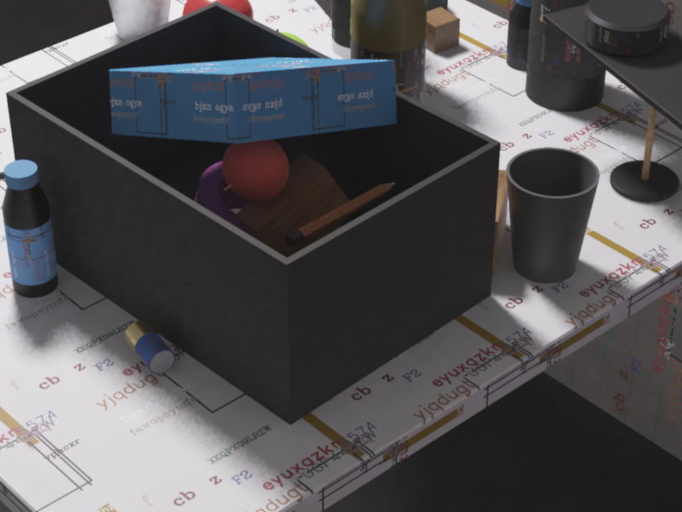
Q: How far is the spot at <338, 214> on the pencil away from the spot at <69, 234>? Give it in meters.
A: I get 0.27m.
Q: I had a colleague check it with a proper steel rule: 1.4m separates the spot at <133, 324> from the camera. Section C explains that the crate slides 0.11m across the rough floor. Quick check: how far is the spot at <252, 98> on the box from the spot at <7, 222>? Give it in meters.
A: It comes to 0.26m.
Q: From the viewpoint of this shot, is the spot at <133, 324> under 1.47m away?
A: yes
